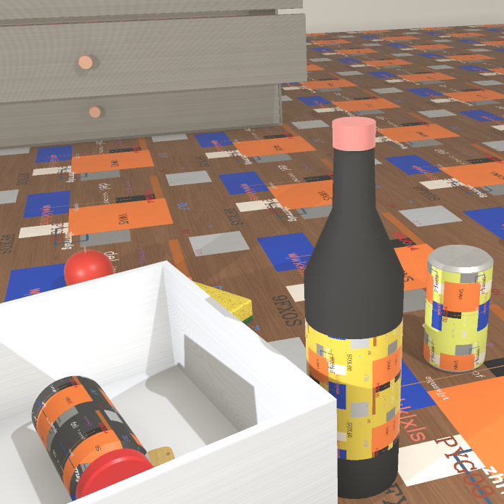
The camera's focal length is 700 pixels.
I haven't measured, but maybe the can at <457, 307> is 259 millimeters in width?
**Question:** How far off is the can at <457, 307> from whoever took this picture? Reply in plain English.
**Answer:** Measured from the camera, the can at <457, 307> is 706 millimeters away.

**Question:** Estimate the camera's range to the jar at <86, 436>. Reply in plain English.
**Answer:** The camera sees the jar at <86, 436> at a depth of 548 millimeters.

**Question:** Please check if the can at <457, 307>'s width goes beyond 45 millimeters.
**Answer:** yes

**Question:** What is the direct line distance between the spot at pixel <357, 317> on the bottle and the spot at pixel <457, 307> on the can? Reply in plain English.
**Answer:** In the real scene, the spot at pixel <357, 317> on the bottle and the spot at pixel <457, 307> on the can are separated by 227 millimeters, point to point.

